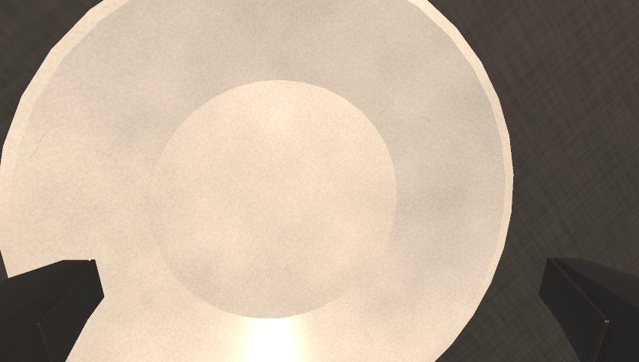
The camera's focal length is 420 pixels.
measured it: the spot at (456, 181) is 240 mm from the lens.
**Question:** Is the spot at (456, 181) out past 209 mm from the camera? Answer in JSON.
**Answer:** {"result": true}

